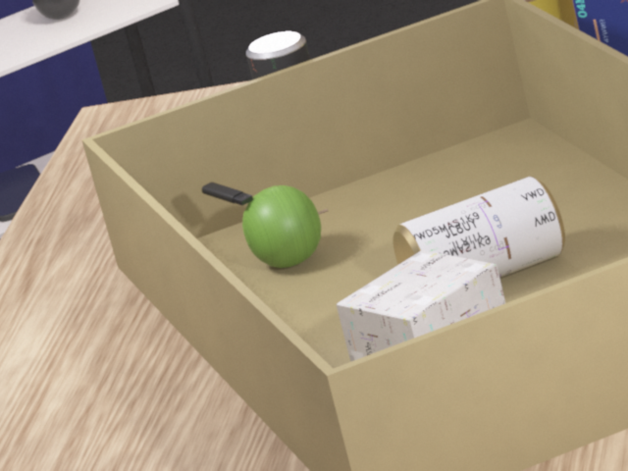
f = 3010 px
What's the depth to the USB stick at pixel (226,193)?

About 2.47 metres

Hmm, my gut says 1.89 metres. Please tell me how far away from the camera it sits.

About 2.47 metres

